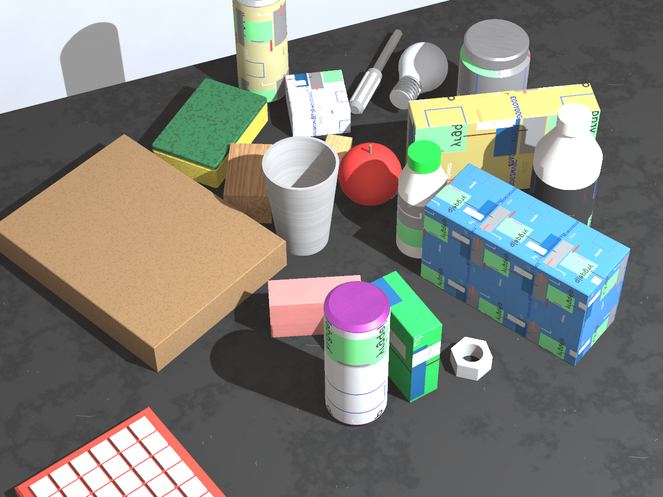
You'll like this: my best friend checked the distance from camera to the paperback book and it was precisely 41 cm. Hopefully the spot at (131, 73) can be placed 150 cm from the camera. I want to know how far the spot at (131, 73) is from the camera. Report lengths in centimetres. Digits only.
180.3
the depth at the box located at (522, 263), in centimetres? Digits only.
119.8
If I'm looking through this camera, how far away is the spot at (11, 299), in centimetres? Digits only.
129.6
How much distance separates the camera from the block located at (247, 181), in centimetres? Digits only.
134.3
